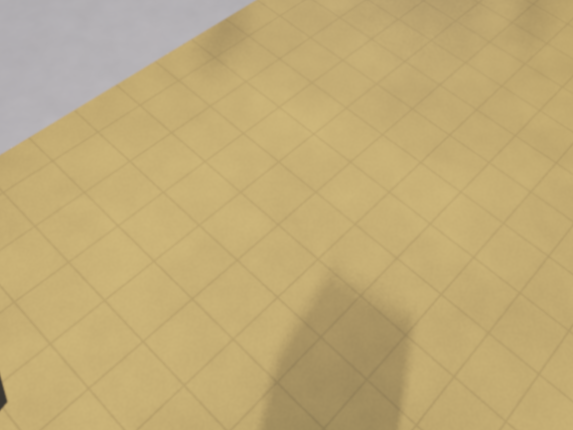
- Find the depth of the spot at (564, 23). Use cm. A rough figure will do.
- 25 cm
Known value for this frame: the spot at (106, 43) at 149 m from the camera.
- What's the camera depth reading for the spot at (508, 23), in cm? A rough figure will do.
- 25 cm
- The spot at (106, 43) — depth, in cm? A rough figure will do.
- I think there's been a mix-up: it looks like 149 cm, not 149 m.
